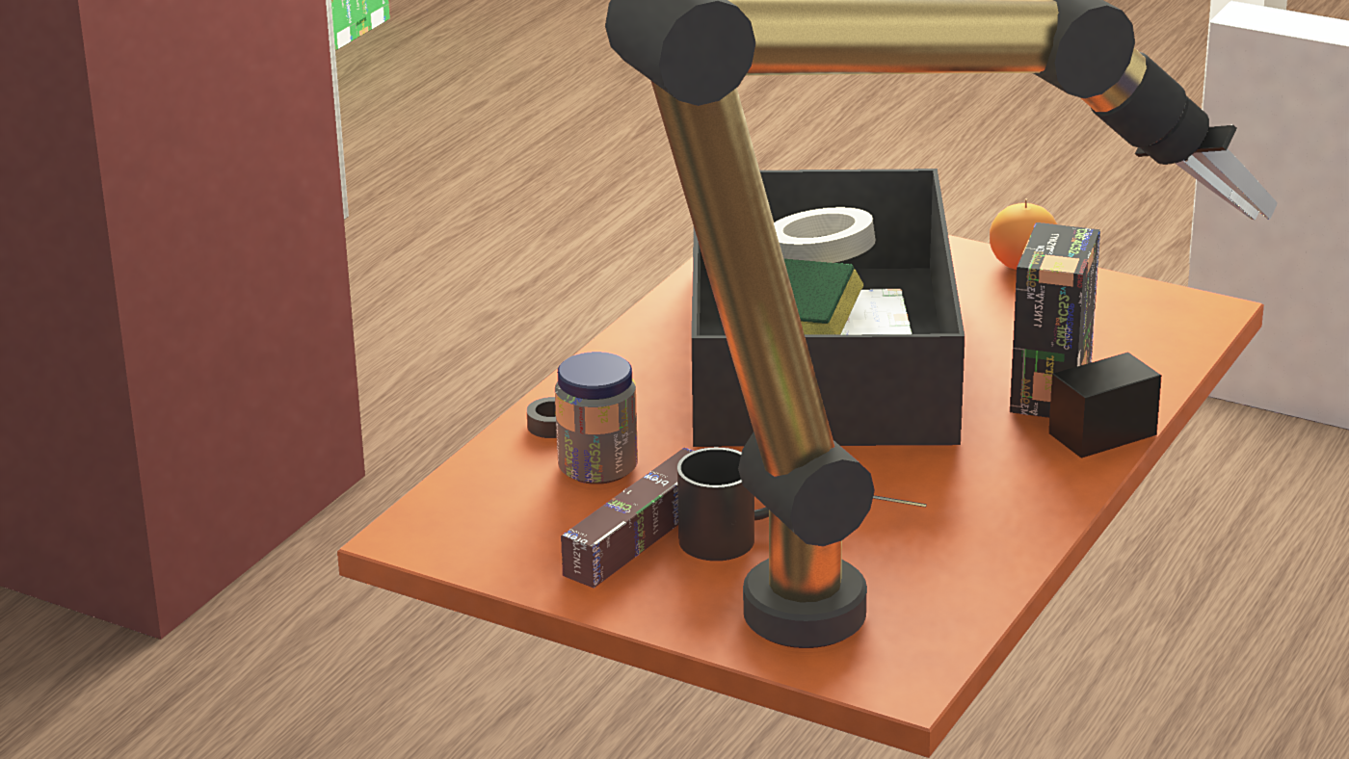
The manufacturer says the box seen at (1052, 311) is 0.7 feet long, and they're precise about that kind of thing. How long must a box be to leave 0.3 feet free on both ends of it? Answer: 1.3 feet.
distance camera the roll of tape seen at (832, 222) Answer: 10.6 feet.
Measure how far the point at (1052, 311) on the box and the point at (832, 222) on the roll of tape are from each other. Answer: 1.2 feet.
